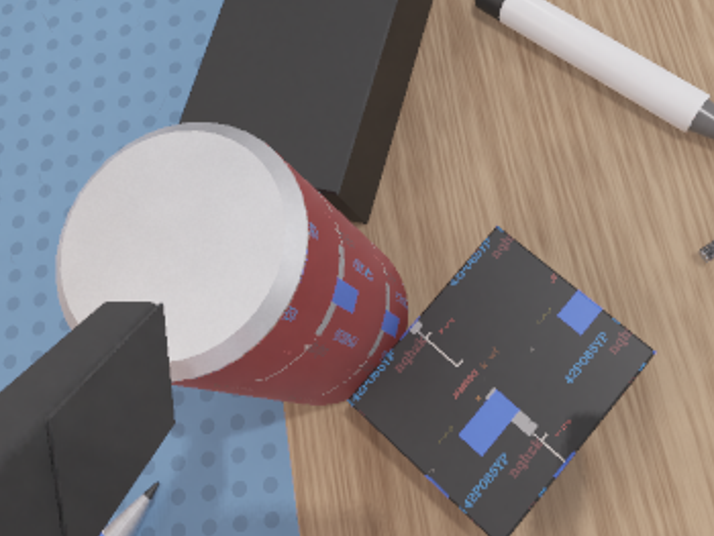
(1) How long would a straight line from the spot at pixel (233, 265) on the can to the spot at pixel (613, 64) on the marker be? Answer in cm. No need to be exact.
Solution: 17 cm.
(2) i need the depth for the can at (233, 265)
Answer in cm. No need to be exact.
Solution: 19 cm.
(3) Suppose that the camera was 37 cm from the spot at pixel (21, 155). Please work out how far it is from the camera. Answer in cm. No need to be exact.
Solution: 37 cm.
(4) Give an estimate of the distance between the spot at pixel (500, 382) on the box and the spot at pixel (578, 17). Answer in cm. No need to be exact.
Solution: 16 cm.
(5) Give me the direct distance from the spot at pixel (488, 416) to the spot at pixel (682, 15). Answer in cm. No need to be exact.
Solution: 18 cm.
